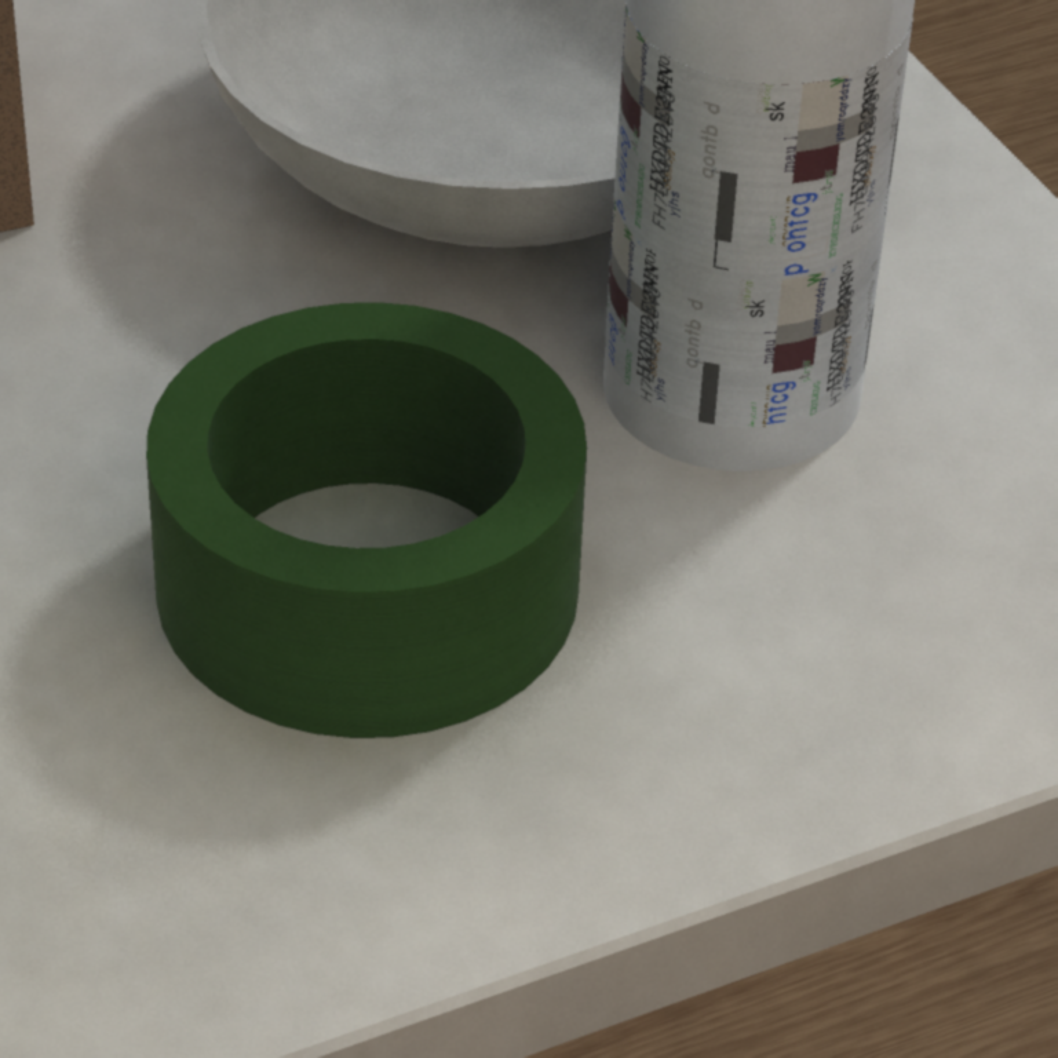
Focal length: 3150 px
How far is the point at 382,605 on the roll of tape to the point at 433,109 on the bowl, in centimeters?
25.4 cm
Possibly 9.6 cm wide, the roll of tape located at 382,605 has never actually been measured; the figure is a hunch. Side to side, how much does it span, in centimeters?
10.2 cm
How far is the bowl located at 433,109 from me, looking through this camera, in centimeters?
92.7 cm
